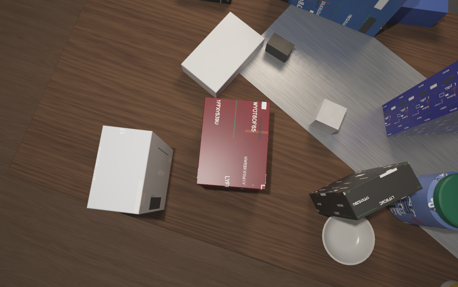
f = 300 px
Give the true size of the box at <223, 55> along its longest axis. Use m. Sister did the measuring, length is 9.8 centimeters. 0.098 meters
